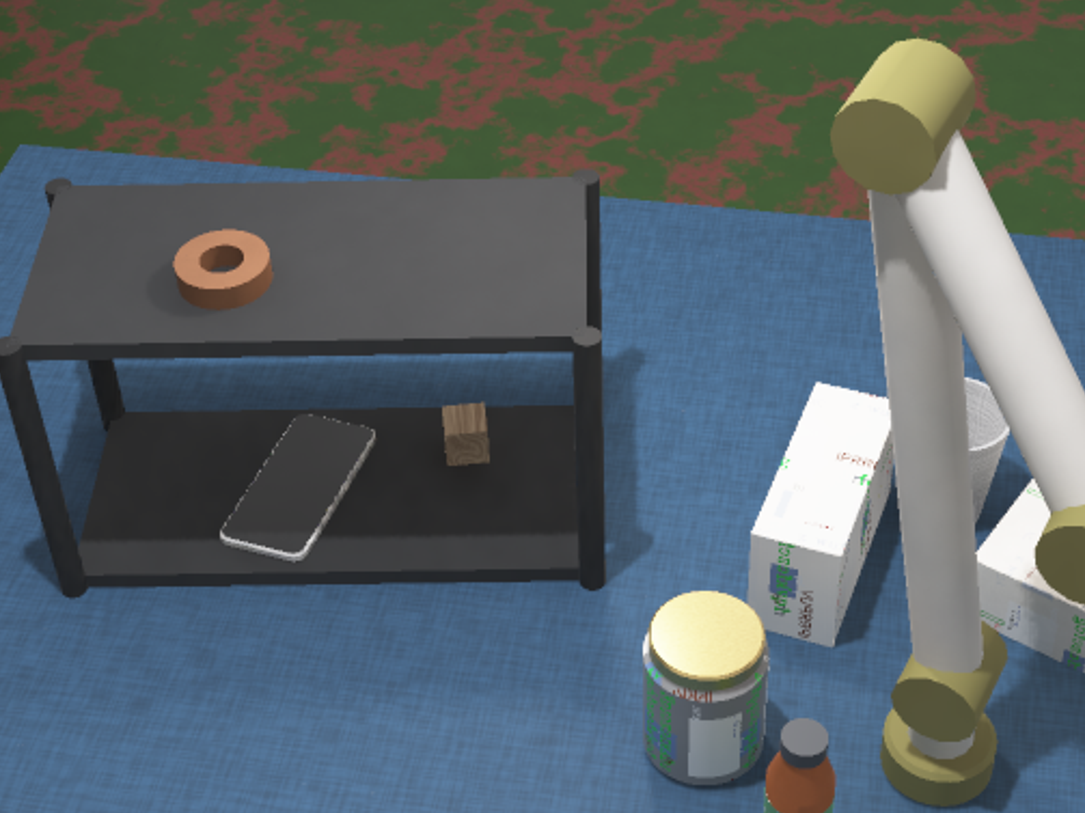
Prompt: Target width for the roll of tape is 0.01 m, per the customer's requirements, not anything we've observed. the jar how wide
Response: about 0.08 m

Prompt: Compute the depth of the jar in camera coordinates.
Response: about 1.32 m

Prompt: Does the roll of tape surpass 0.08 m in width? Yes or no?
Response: no

